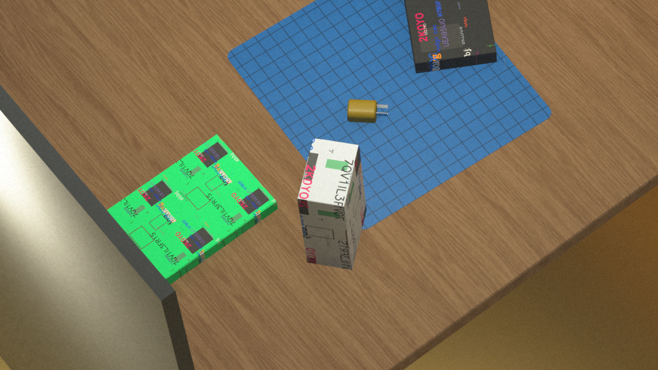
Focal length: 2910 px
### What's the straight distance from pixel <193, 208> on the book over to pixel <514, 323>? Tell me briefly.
Roughly 0.82 m.

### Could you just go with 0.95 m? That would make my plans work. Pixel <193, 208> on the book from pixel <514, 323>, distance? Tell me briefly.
Around 0.82 m.

